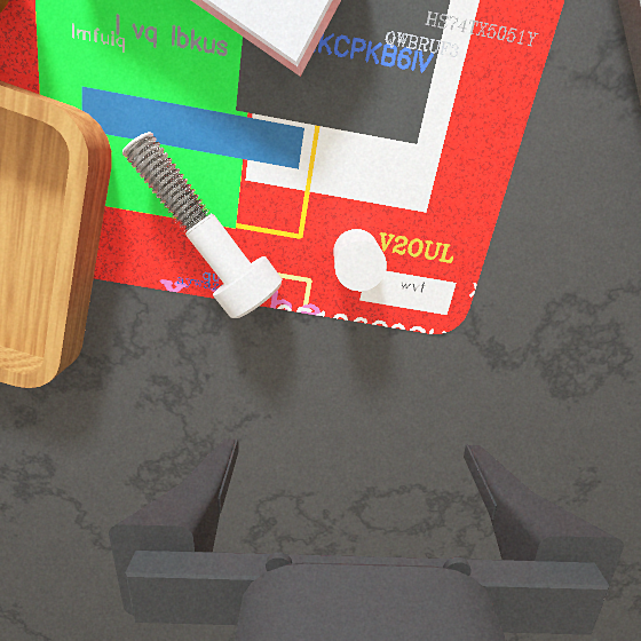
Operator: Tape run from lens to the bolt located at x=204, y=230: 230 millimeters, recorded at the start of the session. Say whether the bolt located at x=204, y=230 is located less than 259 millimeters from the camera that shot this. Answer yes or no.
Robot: yes
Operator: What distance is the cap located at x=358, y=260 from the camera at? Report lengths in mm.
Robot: 225 millimeters
